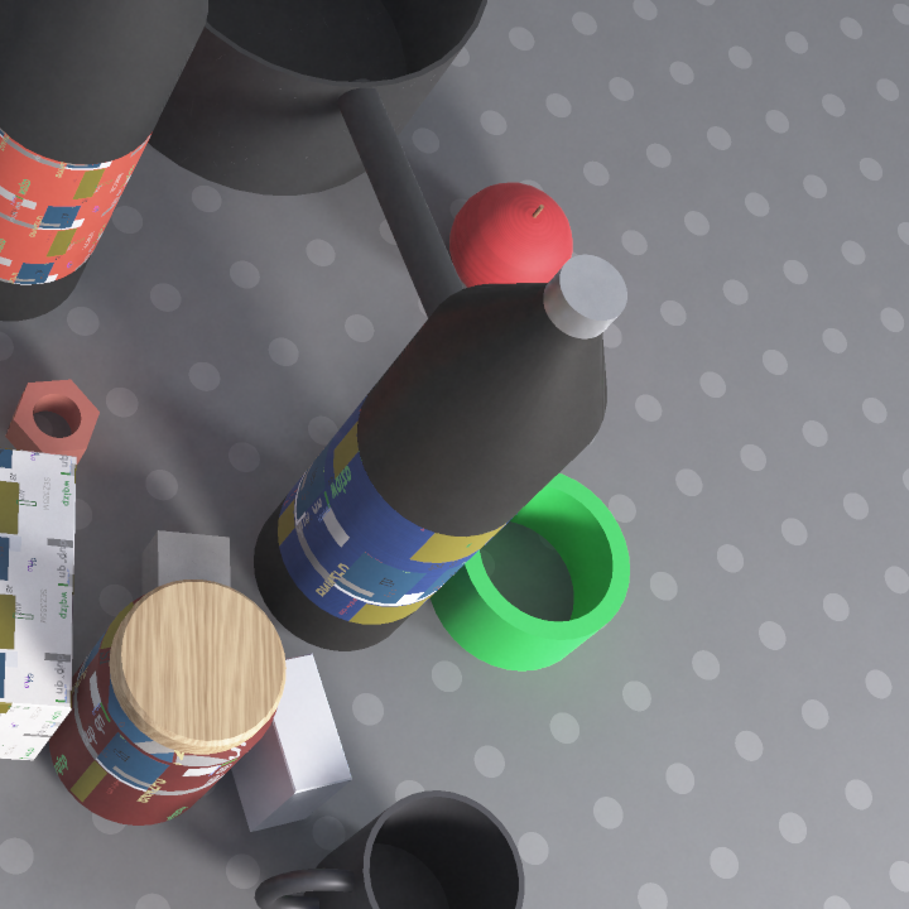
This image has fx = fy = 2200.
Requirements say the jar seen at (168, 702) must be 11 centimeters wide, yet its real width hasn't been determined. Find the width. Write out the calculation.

Distance from the camera ≈ 96.1 cm
Edge pixels: (101, 637), (231, 767)
Span in pixels = √((231 − 101)² + (767 − 637)²) = 184 px
Physical span = distance from the camera × span in pixels ÷ focal length = 96.1 × 184 ÷ 2200 = 8.0 cm
